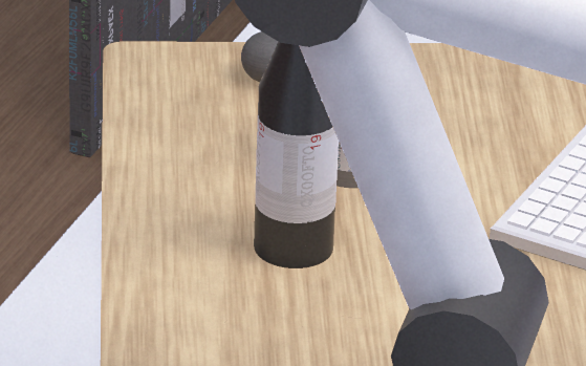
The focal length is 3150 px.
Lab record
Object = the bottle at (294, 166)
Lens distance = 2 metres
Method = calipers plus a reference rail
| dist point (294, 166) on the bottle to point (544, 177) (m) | 0.2 |
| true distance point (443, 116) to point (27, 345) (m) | 0.4 |
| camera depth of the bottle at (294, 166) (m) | 2 |
